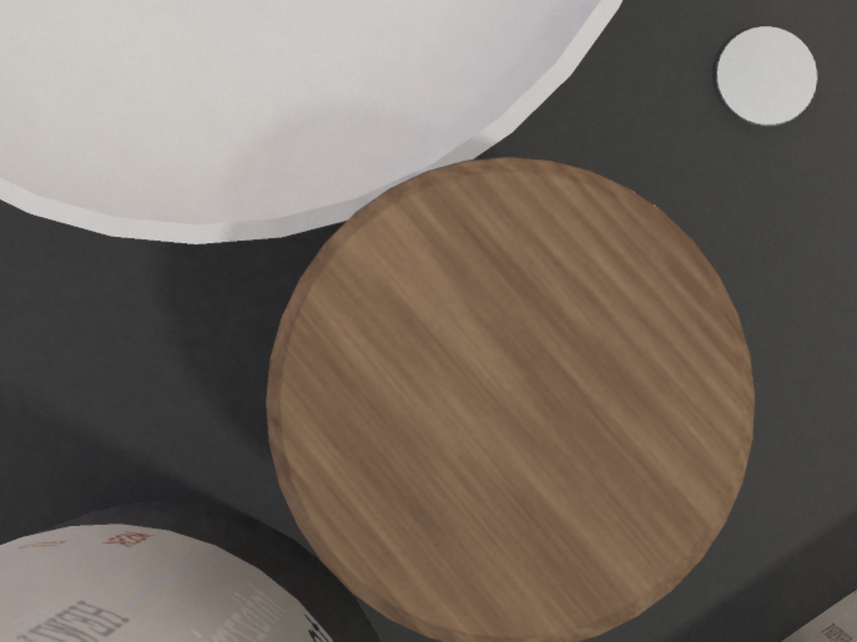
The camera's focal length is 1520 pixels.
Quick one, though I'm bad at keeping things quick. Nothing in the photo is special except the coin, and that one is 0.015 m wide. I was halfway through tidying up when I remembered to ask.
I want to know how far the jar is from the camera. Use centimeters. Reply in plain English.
That's 14.5 centimetres.
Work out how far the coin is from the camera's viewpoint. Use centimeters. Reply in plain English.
The camera is 22.6 centimetres from the coin.
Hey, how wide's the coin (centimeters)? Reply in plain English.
From what you told me, 1.5 centimetres.
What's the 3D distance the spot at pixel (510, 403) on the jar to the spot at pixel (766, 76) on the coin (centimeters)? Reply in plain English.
Straight line: 9.7 centimetres.
